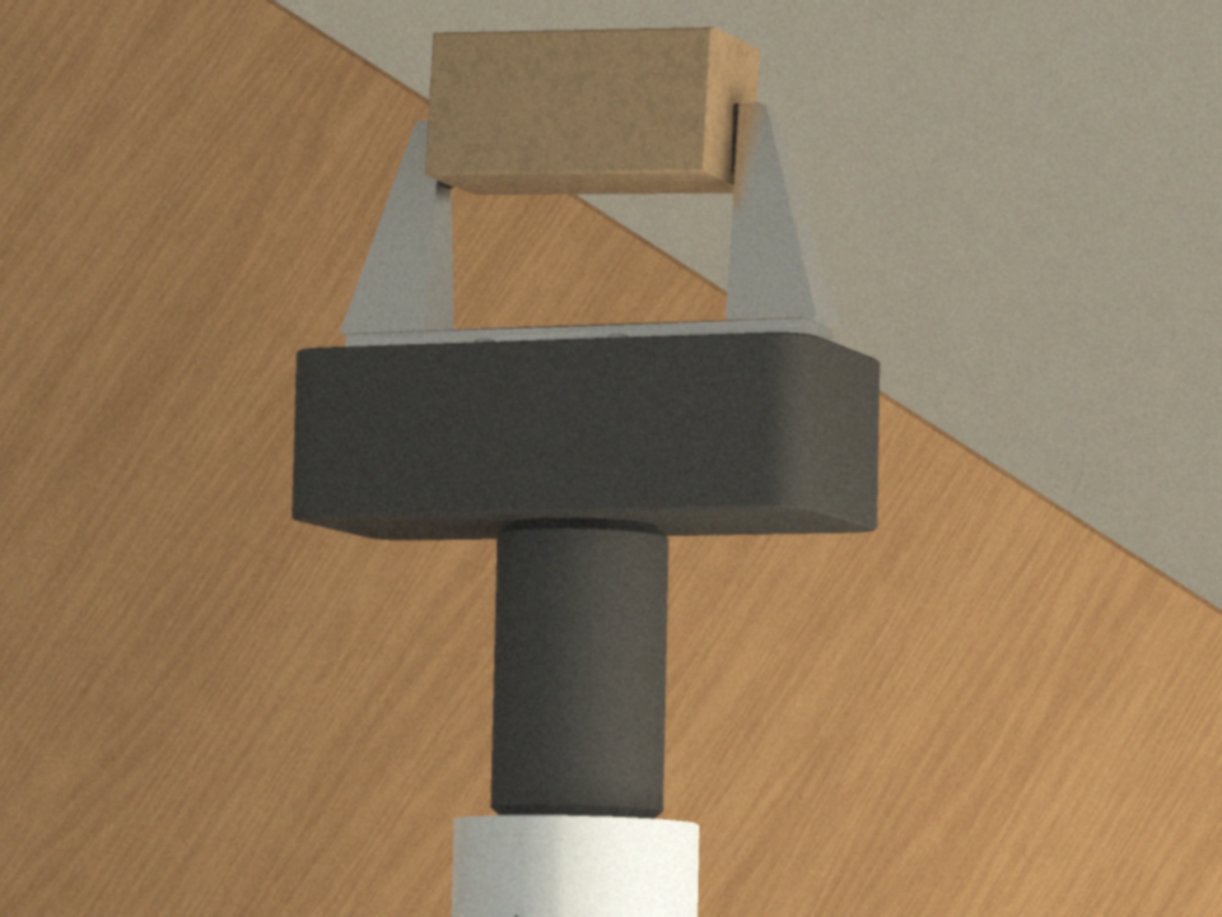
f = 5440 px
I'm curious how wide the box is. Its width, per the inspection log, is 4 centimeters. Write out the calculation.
True span ≈ 4.0 cm (from the question)
No estimate is needed, so the answer is 4.0 cm.
